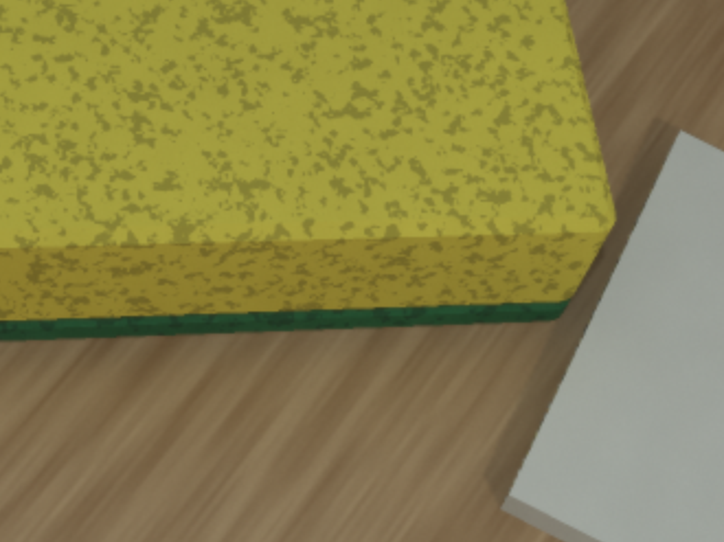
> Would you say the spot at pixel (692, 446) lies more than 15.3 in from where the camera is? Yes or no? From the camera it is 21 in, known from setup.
yes
